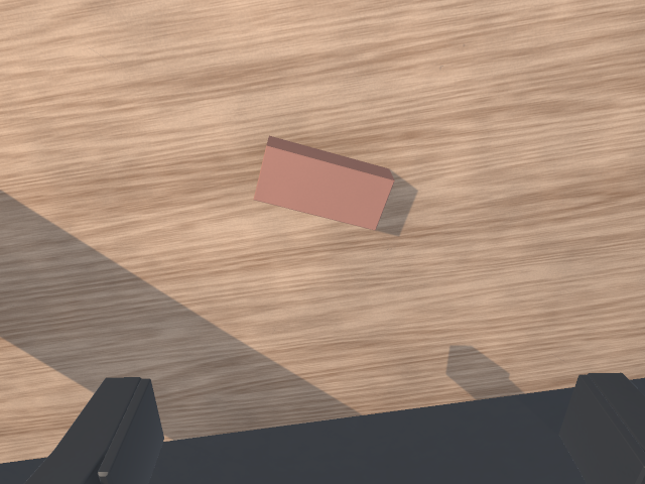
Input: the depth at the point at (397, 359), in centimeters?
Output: 26.7 cm.
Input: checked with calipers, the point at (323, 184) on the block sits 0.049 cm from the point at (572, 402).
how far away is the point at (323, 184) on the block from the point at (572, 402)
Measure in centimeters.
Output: It looks closer to 12.6 cm, so I'd double-check that 0.049 cm.
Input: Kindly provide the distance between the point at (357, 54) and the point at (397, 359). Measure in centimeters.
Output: 16.7 cm.
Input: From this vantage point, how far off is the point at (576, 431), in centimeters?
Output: 9.9 cm.
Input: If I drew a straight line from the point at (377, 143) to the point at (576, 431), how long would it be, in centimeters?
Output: 13.9 cm.
